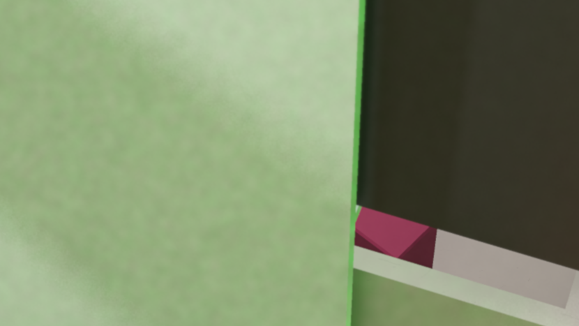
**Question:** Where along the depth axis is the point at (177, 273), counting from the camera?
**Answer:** The camera is 521mm from the point at (177, 273).

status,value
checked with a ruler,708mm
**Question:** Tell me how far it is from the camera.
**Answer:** You said it's 708mm.

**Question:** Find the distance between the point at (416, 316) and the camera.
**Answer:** 691mm from the camera.

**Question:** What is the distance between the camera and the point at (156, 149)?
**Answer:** That's 631mm.

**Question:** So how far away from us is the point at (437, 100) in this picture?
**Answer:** The camera is 565mm from the point at (437, 100).

